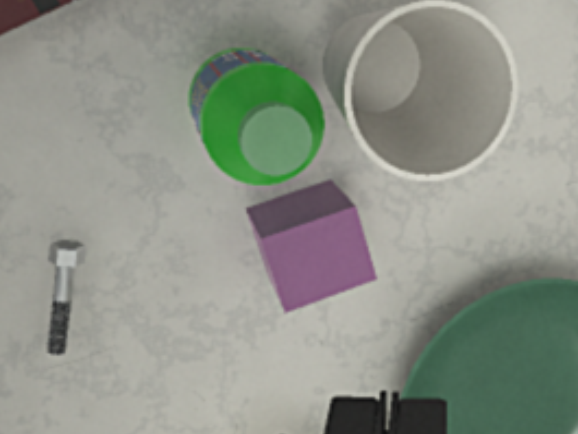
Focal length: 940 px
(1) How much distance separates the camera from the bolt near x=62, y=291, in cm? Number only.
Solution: 51.6
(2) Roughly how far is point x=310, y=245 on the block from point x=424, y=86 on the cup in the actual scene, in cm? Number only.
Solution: 11.4
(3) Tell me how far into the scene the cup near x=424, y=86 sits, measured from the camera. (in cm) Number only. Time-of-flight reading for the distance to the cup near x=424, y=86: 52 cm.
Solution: 52
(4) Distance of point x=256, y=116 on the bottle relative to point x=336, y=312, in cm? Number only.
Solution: 19.6
